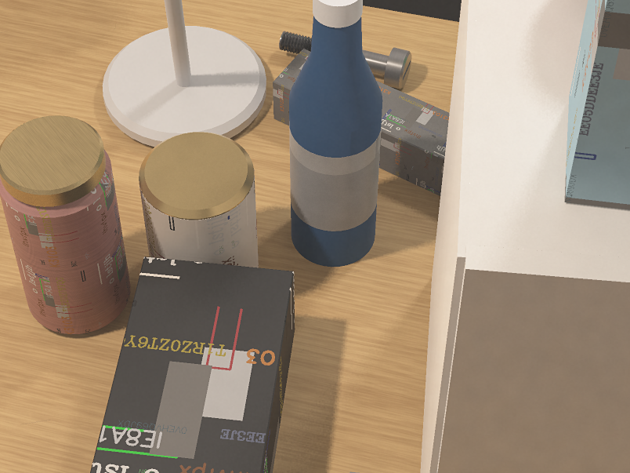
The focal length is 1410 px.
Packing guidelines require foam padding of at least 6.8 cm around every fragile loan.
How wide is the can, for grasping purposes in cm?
7.1 cm.
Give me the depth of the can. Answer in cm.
88.6 cm.
